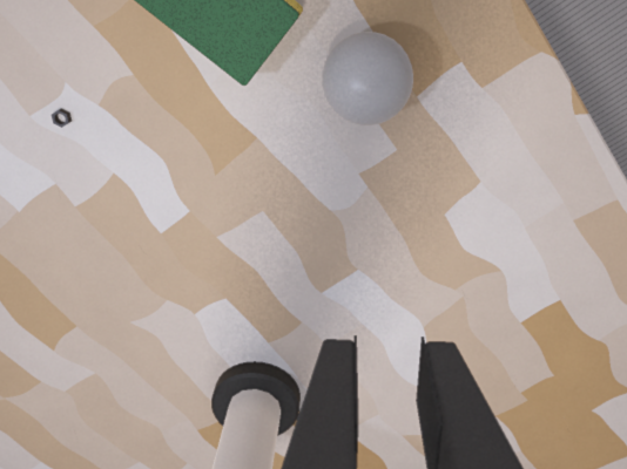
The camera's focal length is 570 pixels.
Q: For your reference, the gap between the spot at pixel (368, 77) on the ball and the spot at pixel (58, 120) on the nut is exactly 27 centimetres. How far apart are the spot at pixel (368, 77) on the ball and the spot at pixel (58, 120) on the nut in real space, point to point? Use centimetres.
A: 27 centimetres
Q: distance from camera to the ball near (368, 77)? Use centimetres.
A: 39 centimetres
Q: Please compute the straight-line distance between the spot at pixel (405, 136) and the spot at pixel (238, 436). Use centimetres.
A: 31.2 centimetres
